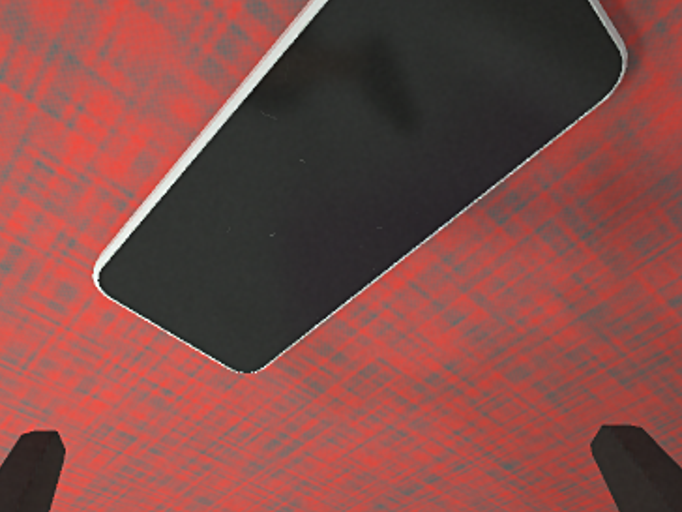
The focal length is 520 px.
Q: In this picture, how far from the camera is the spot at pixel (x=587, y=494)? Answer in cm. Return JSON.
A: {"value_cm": 29.3}
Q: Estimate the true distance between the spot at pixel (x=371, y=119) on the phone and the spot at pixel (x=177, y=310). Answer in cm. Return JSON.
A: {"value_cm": 9}
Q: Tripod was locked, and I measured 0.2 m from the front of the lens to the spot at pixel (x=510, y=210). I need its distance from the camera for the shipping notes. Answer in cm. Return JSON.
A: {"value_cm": 20}
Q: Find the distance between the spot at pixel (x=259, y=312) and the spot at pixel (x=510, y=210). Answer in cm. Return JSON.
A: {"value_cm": 9.9}
